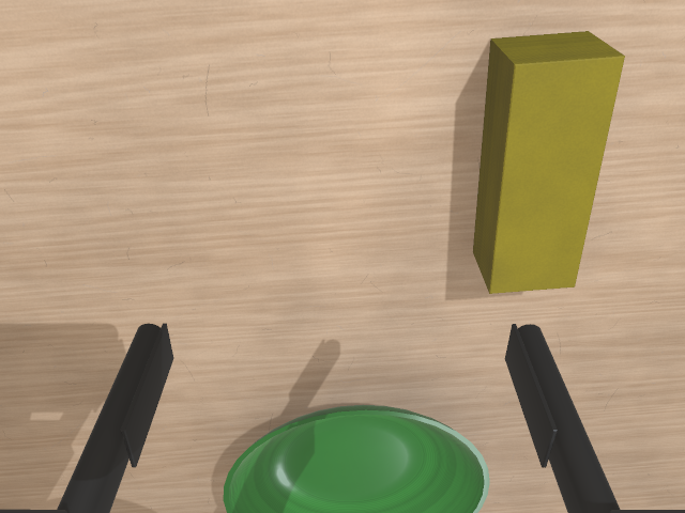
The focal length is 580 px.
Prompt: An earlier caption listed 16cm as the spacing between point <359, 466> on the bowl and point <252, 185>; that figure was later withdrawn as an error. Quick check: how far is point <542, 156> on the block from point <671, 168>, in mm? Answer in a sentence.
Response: Between point <542, 156> on the block and point <671, 168>, the distance is 79 mm.

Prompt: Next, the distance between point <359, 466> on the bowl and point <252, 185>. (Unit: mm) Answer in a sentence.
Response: Point <359, 466> on the bowl and point <252, 185> are 193 mm apart.

